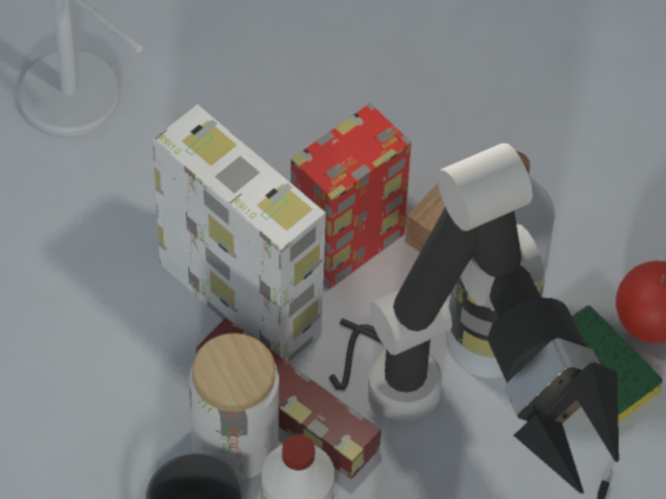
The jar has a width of 0.08 meters.
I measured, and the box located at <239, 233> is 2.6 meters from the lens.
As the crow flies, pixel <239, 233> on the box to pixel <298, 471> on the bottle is 0.23 meters.
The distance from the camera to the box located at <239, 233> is 2.6 meters.
